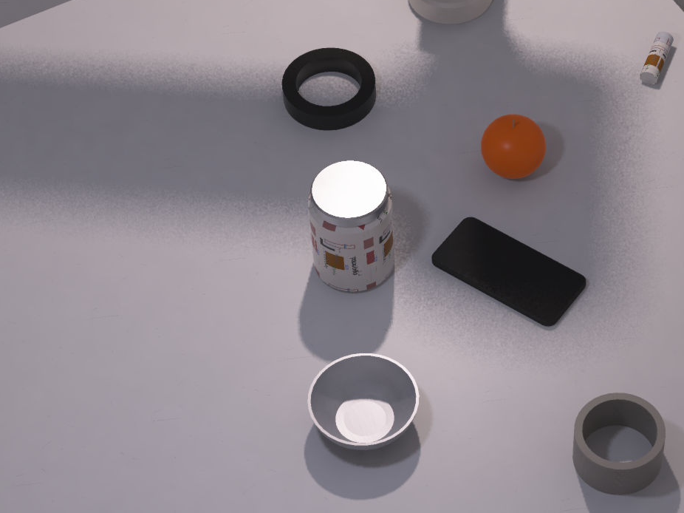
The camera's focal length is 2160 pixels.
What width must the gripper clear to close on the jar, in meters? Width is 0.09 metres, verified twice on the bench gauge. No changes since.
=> 0.09 metres
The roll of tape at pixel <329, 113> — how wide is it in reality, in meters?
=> 0.11 metres
